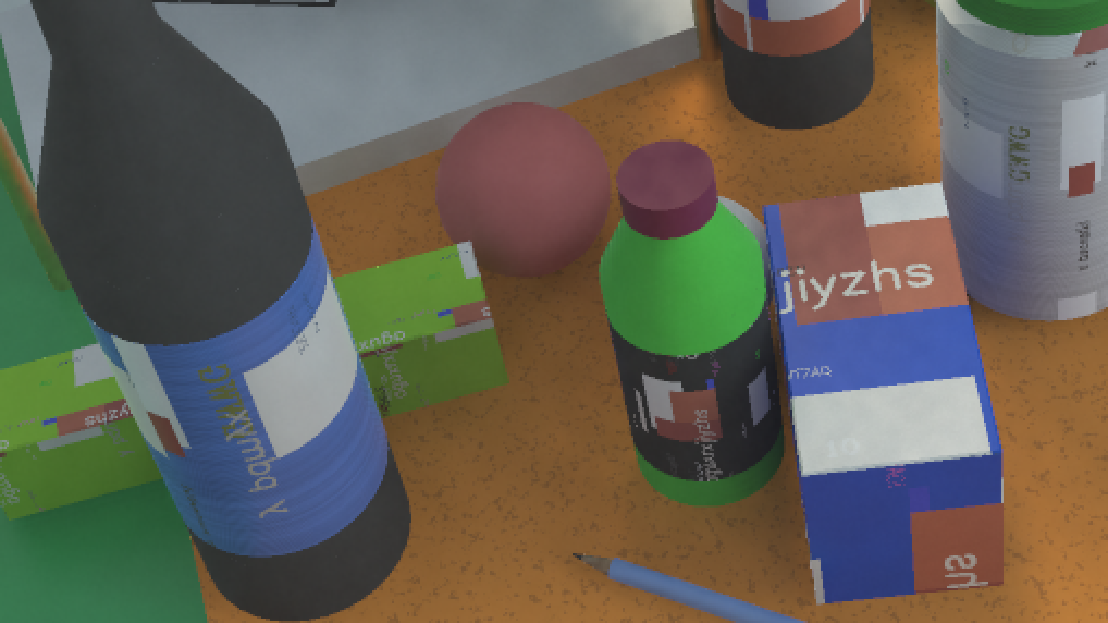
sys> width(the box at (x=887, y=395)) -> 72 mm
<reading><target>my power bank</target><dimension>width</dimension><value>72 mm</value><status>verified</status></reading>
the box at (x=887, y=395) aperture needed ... 72 mm
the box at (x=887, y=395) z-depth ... 787 mm
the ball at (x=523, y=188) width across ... 77 mm
